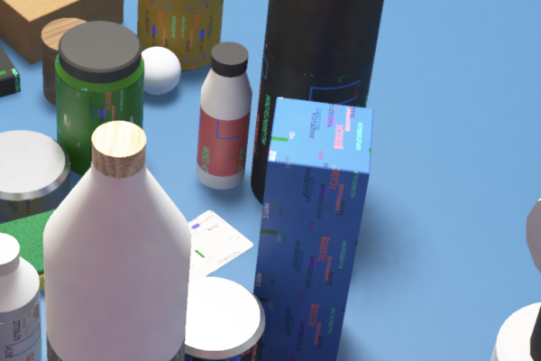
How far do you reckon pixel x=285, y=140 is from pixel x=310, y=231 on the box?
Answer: 68 mm
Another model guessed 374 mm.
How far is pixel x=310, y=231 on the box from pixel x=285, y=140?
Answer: 68 mm
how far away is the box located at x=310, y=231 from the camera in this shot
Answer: 970 mm
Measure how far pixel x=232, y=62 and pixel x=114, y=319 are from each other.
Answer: 361 mm
